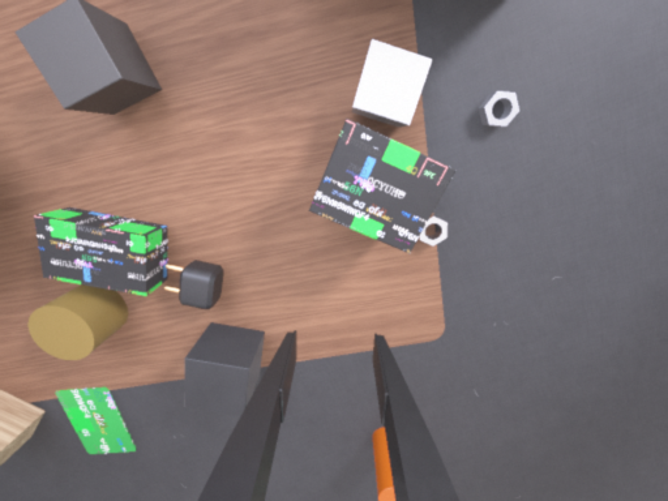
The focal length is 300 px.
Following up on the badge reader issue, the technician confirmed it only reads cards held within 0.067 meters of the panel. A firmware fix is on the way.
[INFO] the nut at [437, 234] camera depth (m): 0.226
